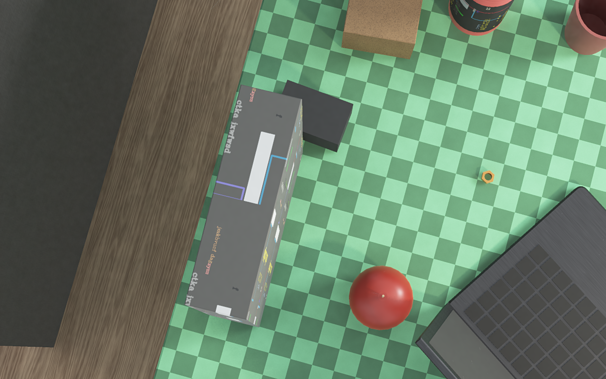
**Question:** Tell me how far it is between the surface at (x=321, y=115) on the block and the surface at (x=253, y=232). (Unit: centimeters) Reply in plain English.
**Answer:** The straight-line distance between the surface at (x=321, y=115) on the block and the surface at (x=253, y=232) is 29.2cm.

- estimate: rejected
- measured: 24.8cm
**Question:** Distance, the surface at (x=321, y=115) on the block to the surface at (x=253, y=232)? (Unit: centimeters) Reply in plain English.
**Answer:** Measured in 3D, the distance from the surface at (x=321, y=115) on the block to the surface at (x=253, y=232) is 24.8cm.

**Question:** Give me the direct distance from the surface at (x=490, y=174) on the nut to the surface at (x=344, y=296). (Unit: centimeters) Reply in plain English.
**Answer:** A straight line from the surface at (x=490, y=174) on the nut to the surface at (x=344, y=296) would be 18cm long.

